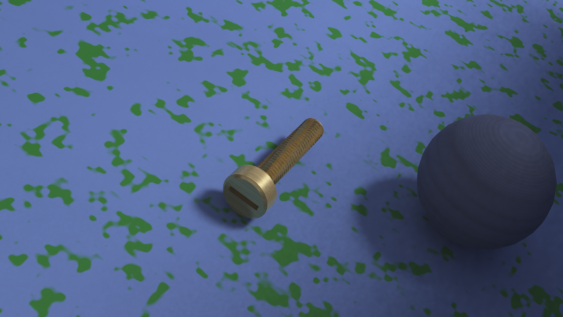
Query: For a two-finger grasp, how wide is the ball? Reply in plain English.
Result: It's about 4.1 cm across.
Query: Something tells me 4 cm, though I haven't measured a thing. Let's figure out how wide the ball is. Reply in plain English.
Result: Probably around 4.1 cm.
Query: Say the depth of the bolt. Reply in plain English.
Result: Close to 22.4 cm.
